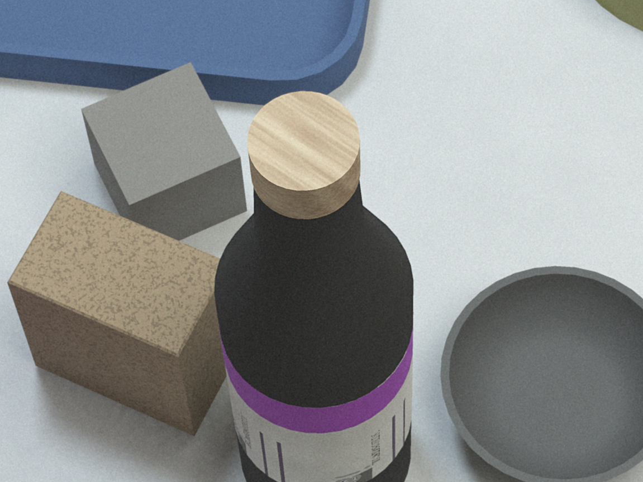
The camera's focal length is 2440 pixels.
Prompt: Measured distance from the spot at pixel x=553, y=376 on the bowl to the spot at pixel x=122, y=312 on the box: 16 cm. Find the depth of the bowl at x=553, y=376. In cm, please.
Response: 85.6

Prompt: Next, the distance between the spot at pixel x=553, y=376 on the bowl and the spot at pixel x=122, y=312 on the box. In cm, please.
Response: 16

